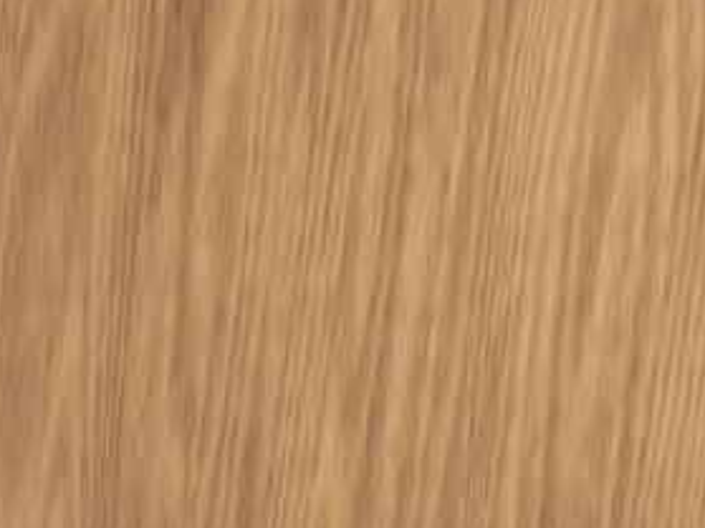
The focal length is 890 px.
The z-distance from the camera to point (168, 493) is 23 centimetres.
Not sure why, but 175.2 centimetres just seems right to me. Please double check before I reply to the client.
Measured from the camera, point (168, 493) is 23 centimetres away.
